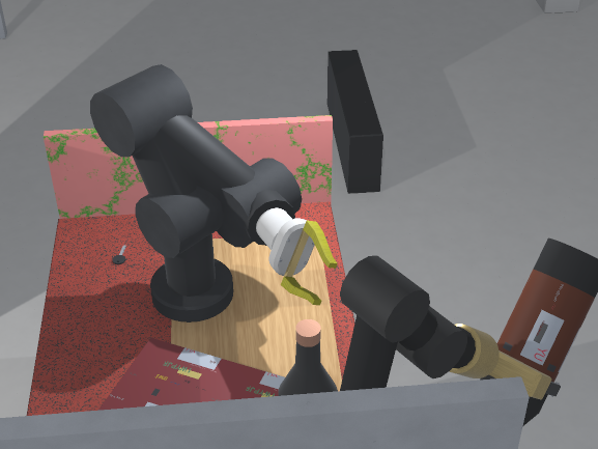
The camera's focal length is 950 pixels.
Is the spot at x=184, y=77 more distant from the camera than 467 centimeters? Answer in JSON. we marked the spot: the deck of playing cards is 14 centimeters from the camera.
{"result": false}

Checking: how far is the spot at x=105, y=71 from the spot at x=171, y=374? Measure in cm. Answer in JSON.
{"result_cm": 273}

